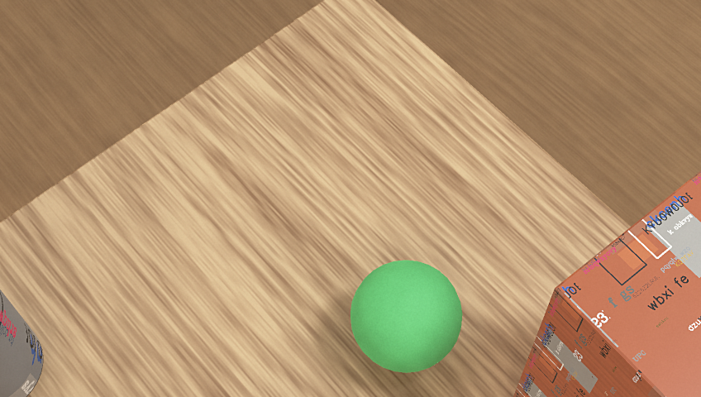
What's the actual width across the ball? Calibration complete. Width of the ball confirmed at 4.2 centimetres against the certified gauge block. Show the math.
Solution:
Real span ≈ 4.2 cm (your figure)
There's nothing to calculate: the width is 4.2 cm.
